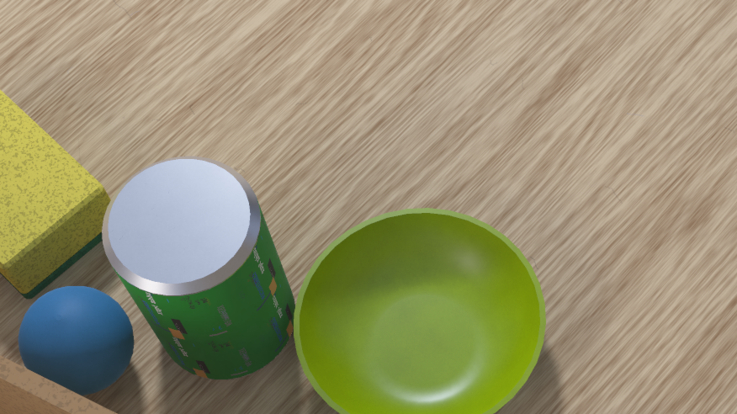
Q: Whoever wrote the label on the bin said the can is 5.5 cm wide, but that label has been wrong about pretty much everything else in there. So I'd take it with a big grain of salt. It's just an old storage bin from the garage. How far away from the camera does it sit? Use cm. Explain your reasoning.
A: Physical span ≈ 7.0 cm
Endpoints: (136, 301), (270, 234)
Span in the image = sqrt((270 - 136)^2 + (301 - 234)^2) = 150 px
Focal length ≈ 1300 px
Depth = focal length * physical span / span in the image = 1300 * 7.0 / 150 = 60.7 cm
